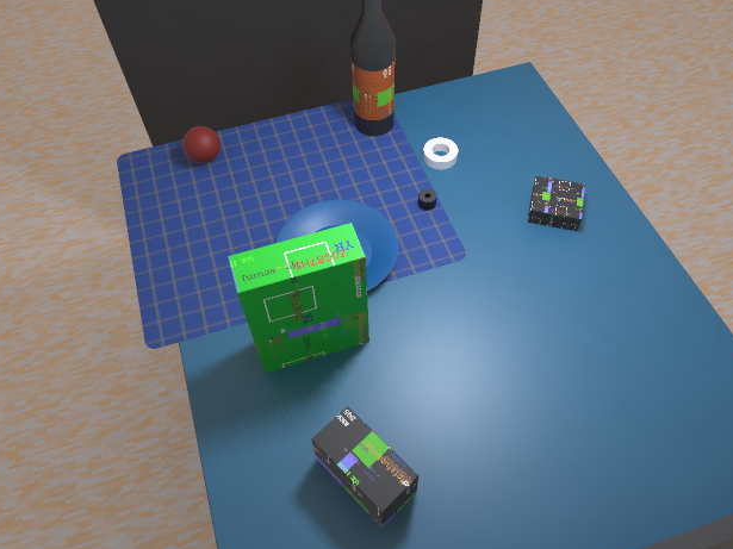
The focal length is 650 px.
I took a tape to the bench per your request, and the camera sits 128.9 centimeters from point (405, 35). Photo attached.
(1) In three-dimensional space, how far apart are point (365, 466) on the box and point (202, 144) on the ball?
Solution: Straight line: 55.5 centimeters.
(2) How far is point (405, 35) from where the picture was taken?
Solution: The depth is 128.9 centimeters.
